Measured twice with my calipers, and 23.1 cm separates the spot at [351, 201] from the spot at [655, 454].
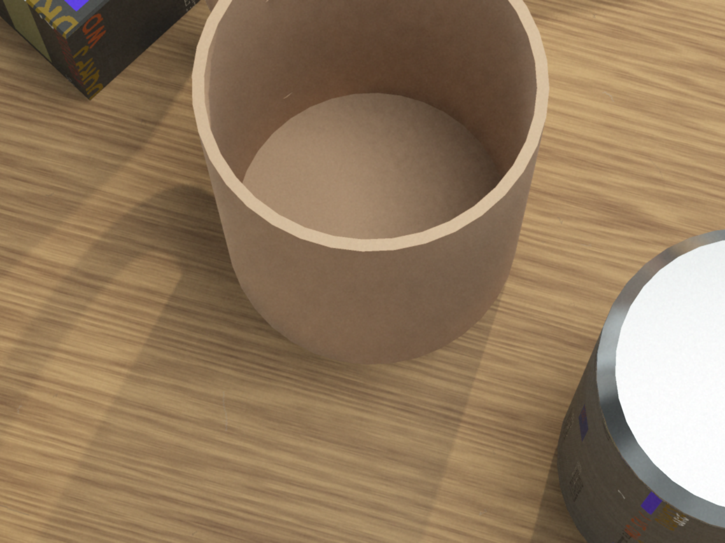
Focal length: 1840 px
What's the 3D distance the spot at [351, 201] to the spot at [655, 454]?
It comes to 23.1 cm.
